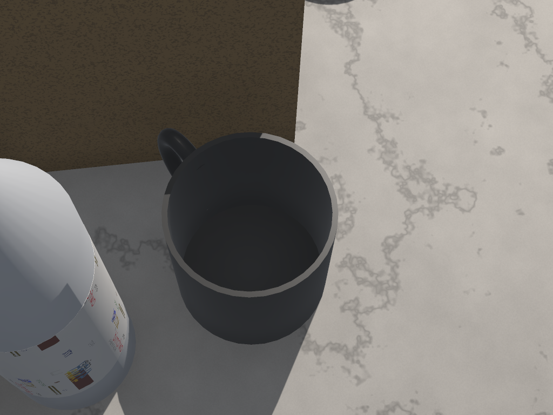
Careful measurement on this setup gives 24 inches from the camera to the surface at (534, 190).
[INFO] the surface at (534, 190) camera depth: 24 inches
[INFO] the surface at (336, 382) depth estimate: 22.2 inches
